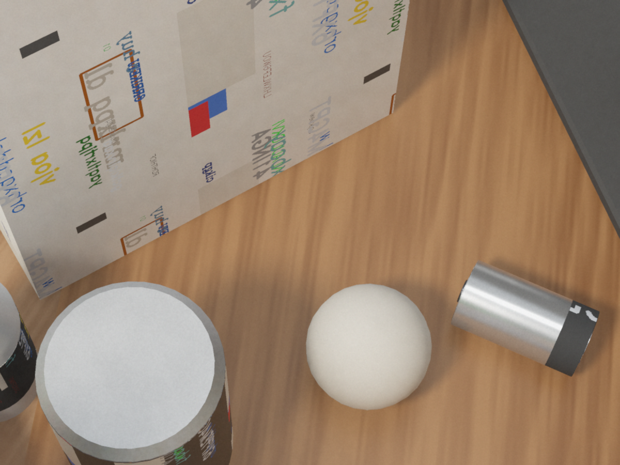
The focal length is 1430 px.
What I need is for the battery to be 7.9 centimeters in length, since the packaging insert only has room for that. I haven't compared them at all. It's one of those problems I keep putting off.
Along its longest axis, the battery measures 6.2 centimeters.
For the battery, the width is 3.2 centimeters.
